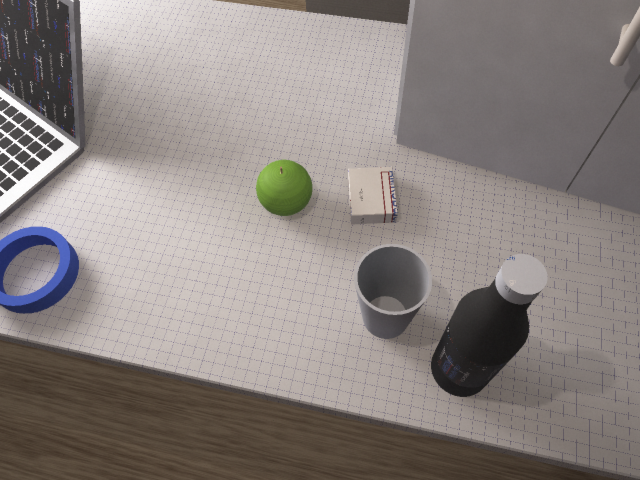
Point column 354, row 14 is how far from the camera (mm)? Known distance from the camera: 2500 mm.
2500 mm
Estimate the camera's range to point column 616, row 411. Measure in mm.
713 mm
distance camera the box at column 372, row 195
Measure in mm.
850 mm
